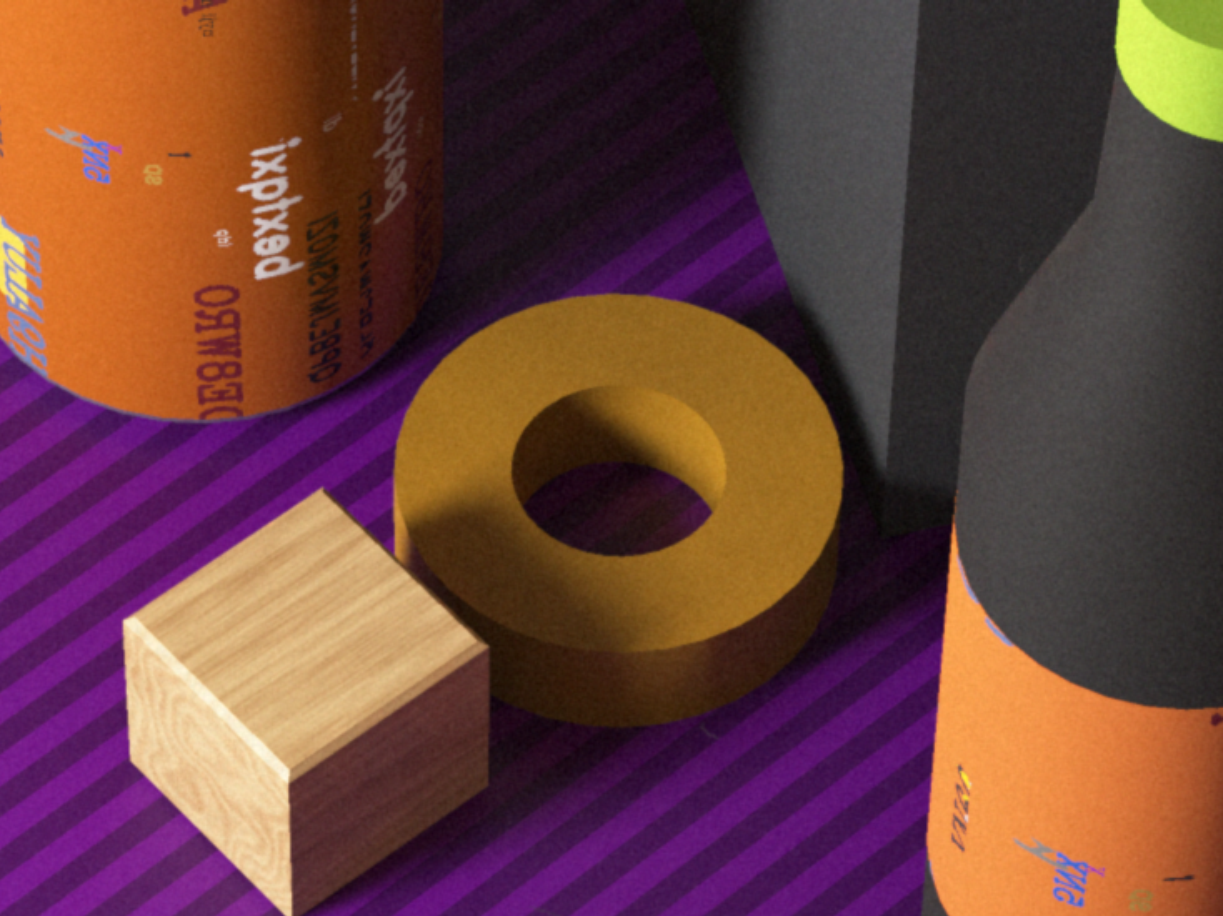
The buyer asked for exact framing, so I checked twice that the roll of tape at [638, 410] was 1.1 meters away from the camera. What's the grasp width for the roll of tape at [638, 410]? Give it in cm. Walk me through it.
Distance from the camera ~ 110.0 cm (given)
Opposite edges: (395, 511), (838, 511)
Size in the image = 838 - 395 = 443 px
Focal length ~ 8180 px
Real size = distance from the camera * size in the image / focal length = 110.0 * 443 / 8180 = 6.0 cm
